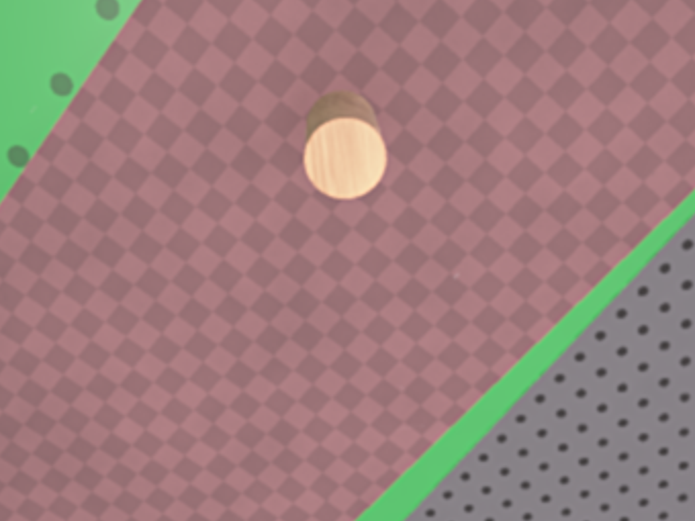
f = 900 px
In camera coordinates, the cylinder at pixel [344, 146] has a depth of 33.1 centimetres.
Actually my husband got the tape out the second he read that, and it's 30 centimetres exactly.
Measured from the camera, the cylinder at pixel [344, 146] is 30 centimetres away.
